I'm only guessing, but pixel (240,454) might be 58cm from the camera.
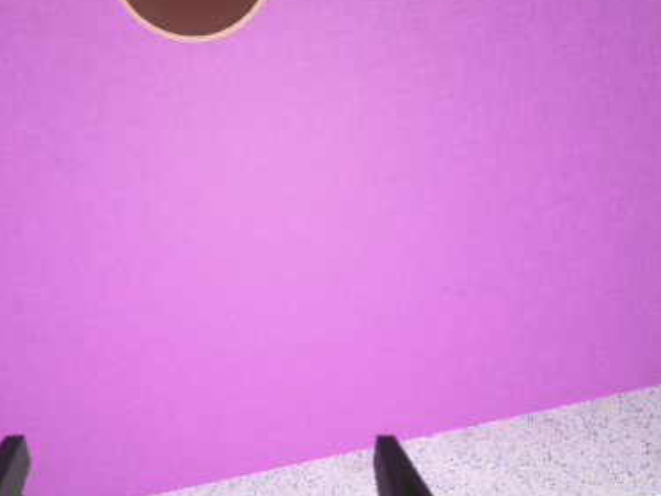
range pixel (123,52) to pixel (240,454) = 43.1cm
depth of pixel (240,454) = 68.1cm
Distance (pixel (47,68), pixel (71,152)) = 6.6cm
